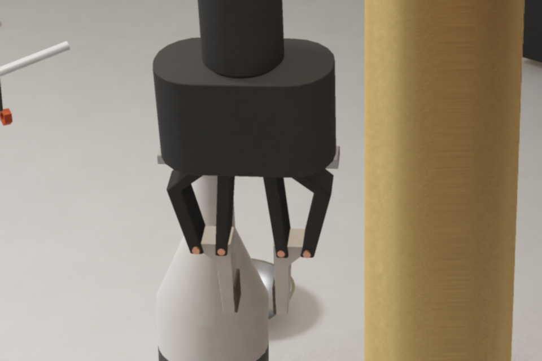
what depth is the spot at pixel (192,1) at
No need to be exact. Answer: 83 in
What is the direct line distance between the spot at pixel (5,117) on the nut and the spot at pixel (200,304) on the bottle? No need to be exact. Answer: 7 in
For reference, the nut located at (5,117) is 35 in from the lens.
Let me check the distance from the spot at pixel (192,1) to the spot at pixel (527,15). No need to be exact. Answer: 21 in
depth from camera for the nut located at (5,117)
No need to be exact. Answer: 35 in
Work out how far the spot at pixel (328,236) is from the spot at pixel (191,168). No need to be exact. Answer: 26 in
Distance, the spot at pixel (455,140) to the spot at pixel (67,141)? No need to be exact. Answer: 50 in
